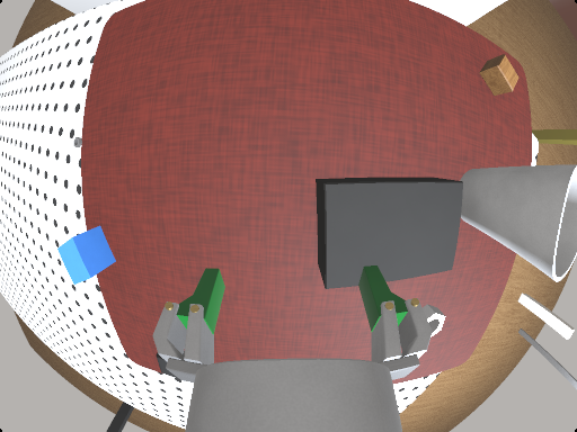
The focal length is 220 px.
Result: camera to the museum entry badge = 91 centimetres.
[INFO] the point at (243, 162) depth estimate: 15.4 centimetres
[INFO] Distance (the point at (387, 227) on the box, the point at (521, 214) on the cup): 9.3 centimetres
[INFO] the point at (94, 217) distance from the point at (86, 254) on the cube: 4.4 centimetres
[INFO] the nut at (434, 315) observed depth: 16.8 centimetres
